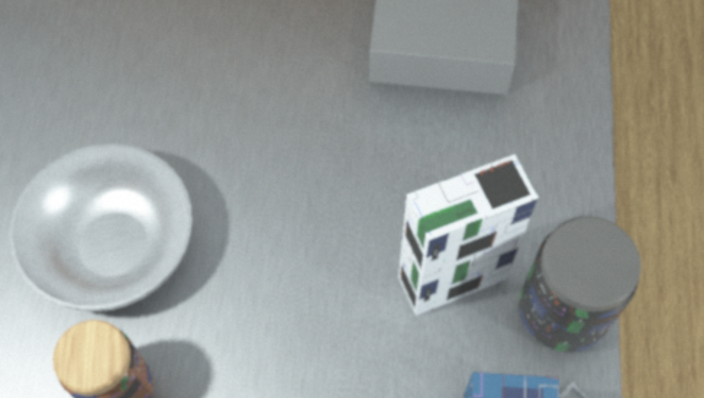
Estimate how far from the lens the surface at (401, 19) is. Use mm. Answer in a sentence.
The scene depth at the surface at (401, 19) is 928 mm.

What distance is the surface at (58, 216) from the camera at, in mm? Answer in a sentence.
The surface at (58, 216) has a depth from the camera of 888 mm.

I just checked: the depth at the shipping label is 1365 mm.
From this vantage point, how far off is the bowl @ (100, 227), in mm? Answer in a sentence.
The camera sees the bowl @ (100, 227) at a depth of 893 mm.

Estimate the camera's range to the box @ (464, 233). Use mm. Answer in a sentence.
The range from the camera to the box @ (464, 233) is 724 mm.

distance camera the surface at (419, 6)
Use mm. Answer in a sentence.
The distance from the camera to the surface at (419, 6) is 934 mm.

